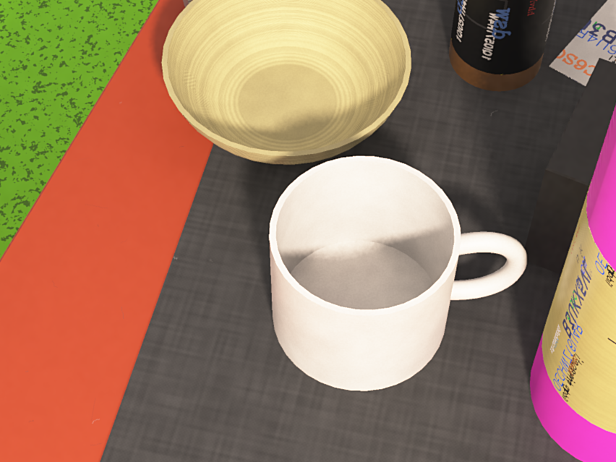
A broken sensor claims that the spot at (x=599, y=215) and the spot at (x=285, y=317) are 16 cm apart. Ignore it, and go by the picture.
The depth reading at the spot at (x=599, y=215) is 49 cm.
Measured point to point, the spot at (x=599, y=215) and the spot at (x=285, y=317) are 18 cm apart.
